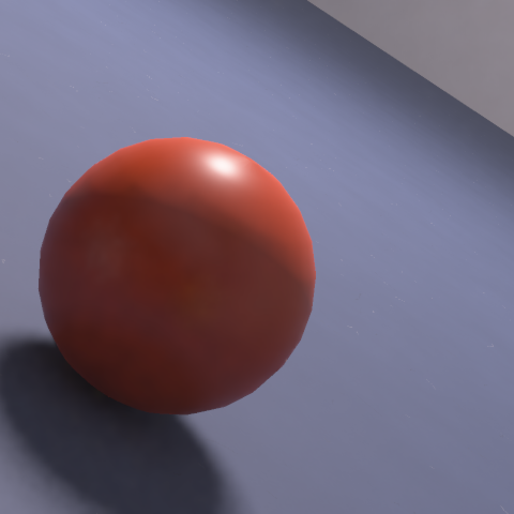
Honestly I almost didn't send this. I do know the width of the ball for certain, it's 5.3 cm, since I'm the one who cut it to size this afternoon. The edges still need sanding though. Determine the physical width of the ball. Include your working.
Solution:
True size = 5.3 cm (from the question)
So the width is 5.3 cm.
